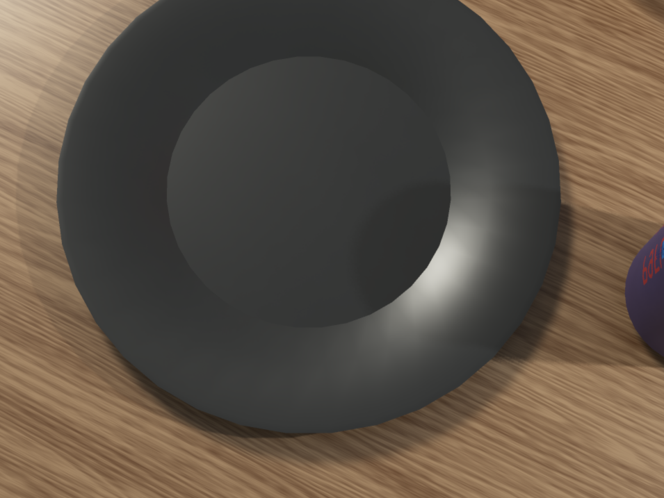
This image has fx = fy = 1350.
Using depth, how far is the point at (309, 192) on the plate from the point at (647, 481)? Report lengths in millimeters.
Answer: ~199 mm
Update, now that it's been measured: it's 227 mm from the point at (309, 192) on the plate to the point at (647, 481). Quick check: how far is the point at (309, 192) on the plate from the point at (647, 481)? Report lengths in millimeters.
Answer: 227 mm
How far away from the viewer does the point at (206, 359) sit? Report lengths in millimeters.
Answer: ~679 mm
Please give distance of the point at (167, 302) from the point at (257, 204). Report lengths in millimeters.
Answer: ~71 mm
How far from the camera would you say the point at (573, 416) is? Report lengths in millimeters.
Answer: ~688 mm
